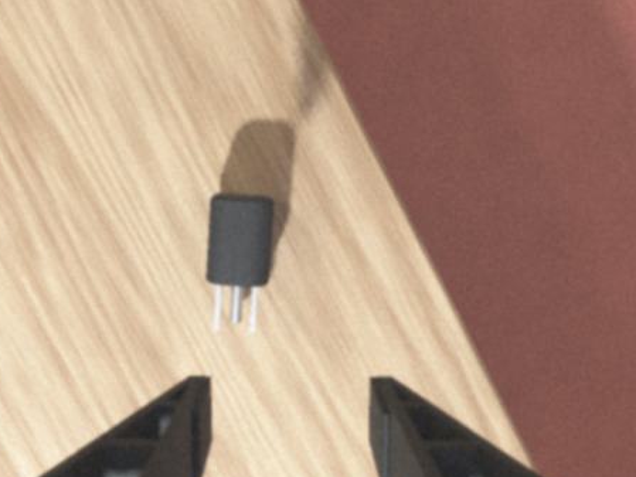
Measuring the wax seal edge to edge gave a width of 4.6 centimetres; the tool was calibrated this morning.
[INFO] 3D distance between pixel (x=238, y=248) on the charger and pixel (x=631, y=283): 85.2 centimetres
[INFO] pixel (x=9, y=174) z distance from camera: 22.8 centimetres
